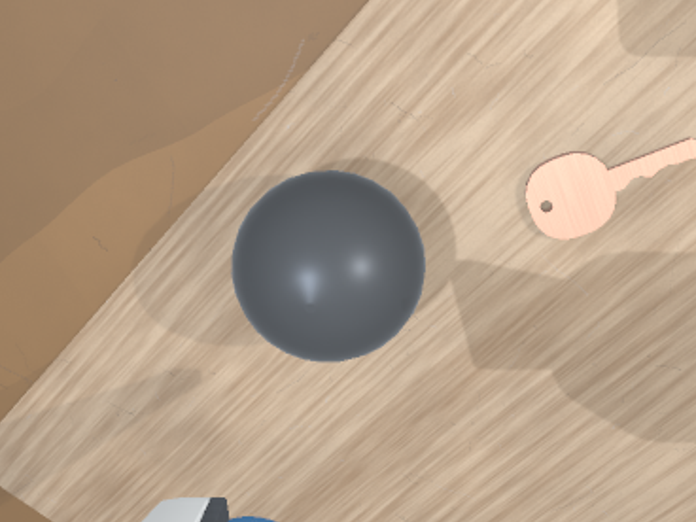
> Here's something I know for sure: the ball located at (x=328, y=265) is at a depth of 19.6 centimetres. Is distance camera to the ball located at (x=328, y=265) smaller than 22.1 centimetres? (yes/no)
yes
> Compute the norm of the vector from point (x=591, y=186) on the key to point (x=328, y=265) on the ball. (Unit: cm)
10.1
